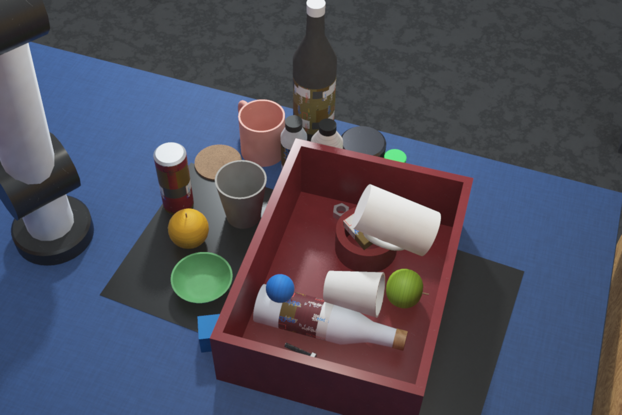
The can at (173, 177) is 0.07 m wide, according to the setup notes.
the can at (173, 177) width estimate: 0.07 m
